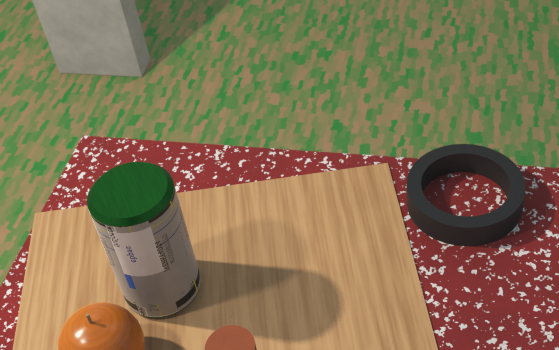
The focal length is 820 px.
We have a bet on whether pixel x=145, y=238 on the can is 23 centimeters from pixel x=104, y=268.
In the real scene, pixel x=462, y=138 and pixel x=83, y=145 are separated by 143 centimeters, point to point.
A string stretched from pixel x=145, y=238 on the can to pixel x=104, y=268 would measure 13 centimeters.
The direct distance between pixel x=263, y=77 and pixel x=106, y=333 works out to 181 centimeters.
